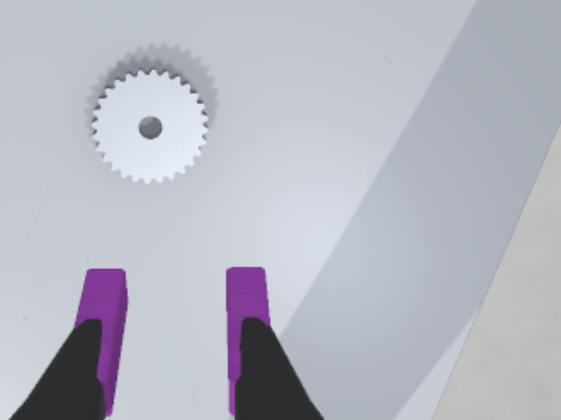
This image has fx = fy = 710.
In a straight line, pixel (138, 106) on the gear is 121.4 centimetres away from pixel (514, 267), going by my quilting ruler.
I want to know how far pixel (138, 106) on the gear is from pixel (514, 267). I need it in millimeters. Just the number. 1214
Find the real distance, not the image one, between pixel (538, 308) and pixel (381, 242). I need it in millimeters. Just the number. 1177
